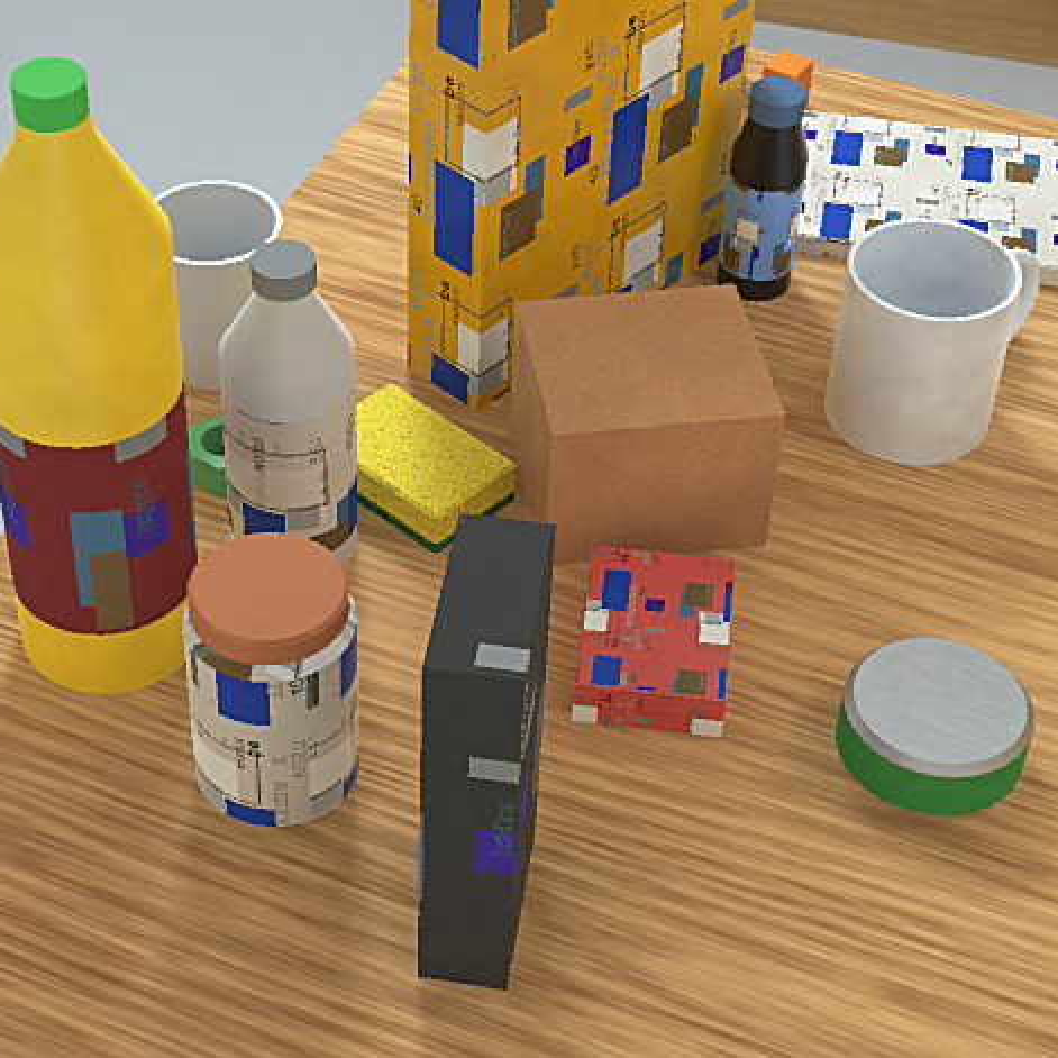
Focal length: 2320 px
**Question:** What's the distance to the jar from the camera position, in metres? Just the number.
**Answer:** 0.969

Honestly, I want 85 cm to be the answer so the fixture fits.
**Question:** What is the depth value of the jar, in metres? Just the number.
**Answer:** 0.969

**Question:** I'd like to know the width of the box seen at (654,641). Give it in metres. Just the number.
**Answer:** 0.068

